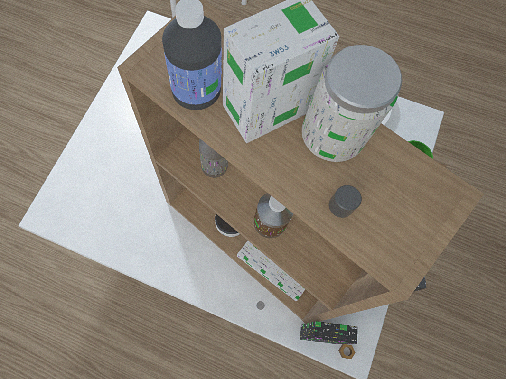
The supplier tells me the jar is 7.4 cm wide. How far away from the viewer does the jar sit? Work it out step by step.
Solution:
Actual span: about 7.4 cm (given)
Edges: (318, 80), (379, 124)
Span in pixels = sqrt((379 - 318)^2 + (124 - 80)^2) = 75 px
Focal length: about 430 px
Distance from the camera = focal length * actual span / span in pixels = 430 * 7.4 / 75 = 42.4 cm
